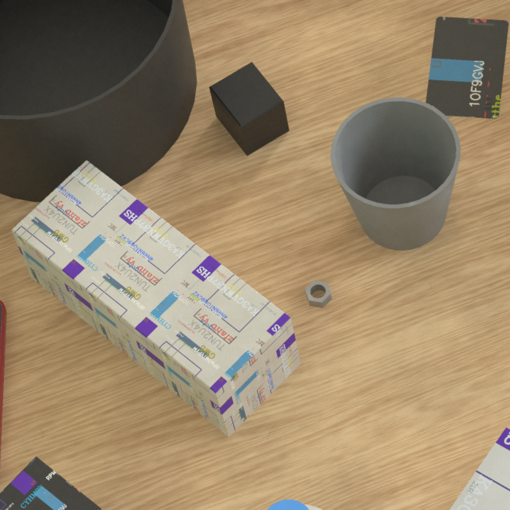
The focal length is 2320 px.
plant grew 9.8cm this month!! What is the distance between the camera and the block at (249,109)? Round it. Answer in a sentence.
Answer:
Seen from the camera, the block at (249,109) lies at a depth of 164cm.
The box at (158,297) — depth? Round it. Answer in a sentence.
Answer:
The depth of the box at (158,297) is 154cm.
